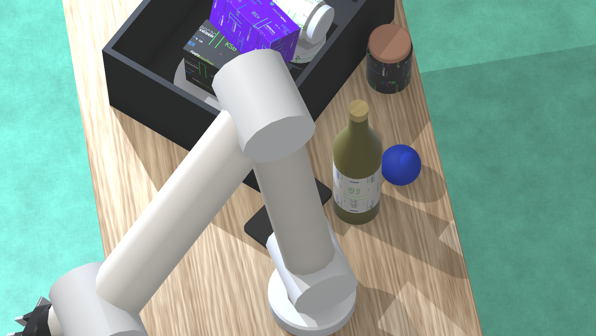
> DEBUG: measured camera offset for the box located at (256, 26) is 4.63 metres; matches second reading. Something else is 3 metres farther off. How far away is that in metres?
7.63
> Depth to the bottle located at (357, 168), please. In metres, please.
4.49
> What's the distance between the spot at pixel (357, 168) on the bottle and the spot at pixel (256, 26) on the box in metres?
0.34
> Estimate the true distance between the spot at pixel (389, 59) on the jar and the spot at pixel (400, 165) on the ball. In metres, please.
0.2
